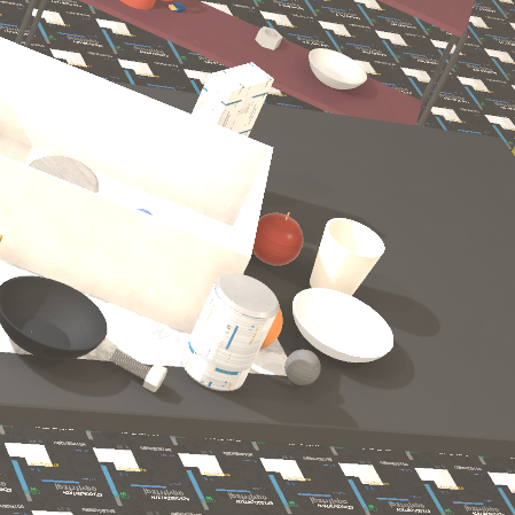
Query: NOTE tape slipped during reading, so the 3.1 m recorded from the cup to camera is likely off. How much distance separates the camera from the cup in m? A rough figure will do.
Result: Maybe 2.7 m.
